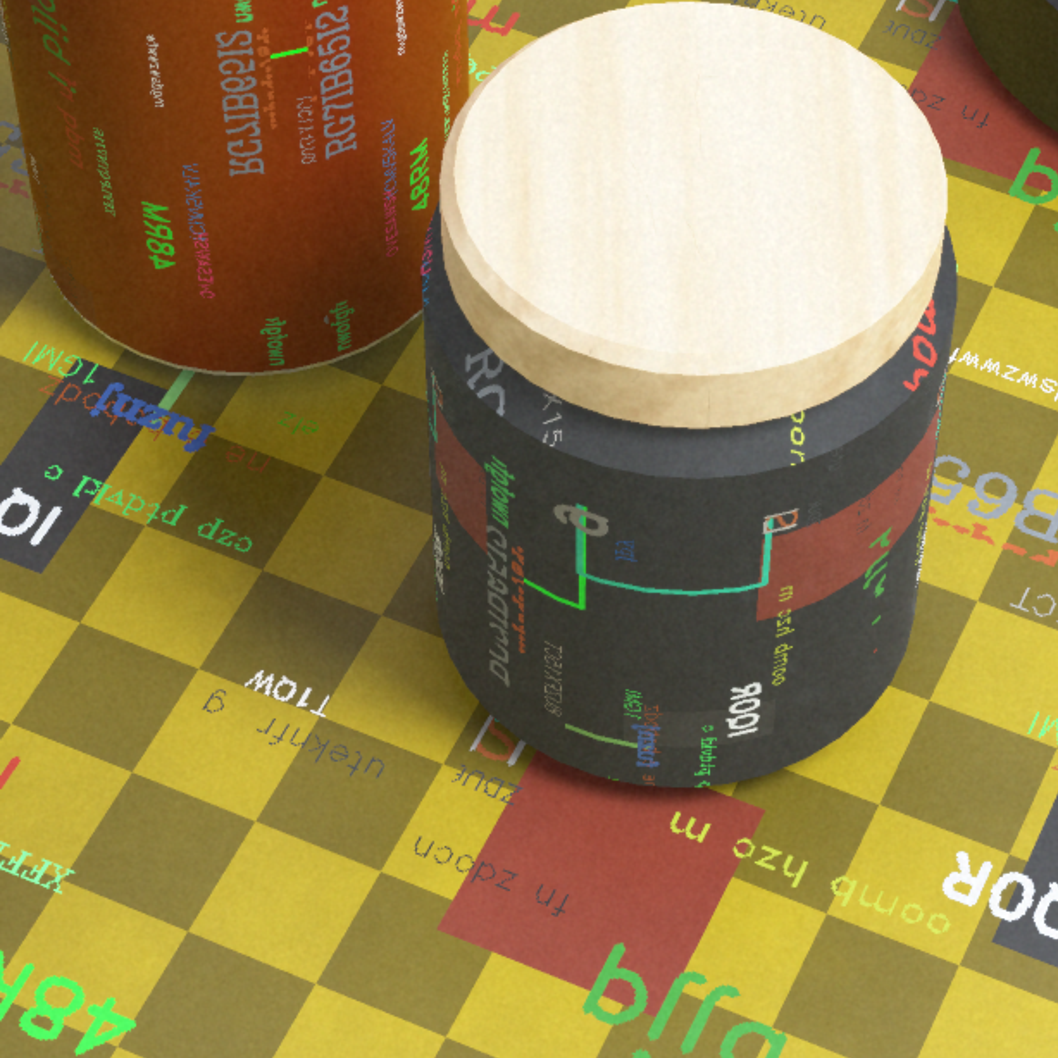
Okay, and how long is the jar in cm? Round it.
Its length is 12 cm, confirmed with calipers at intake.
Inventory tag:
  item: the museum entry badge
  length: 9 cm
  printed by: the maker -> 12 cm.
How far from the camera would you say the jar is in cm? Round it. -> 48 cm.
